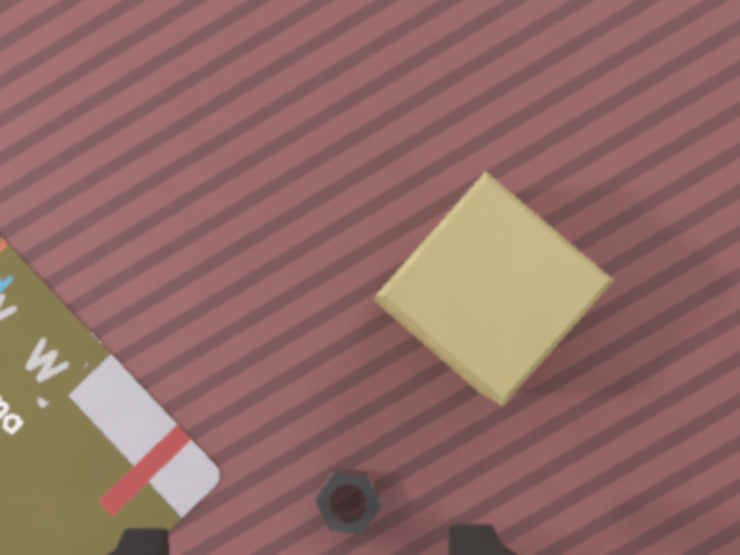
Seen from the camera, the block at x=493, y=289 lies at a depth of 16.9 cm.
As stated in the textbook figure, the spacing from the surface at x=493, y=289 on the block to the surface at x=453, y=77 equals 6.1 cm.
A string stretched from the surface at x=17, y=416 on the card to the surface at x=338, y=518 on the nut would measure 8 cm.
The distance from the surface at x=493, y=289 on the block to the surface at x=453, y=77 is 6.1 cm.
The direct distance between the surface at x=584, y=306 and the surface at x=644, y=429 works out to 4.8 cm.
